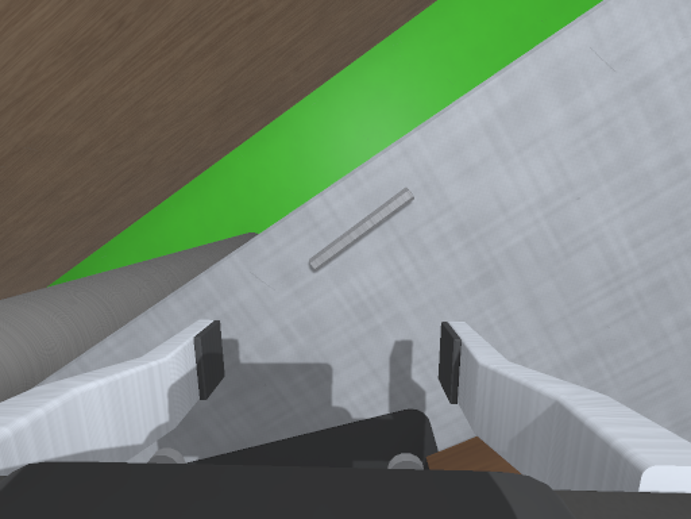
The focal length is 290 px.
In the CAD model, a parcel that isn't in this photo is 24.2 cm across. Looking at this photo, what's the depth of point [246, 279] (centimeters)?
16.4
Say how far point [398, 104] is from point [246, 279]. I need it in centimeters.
69.9
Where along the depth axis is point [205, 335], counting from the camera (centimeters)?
10.2
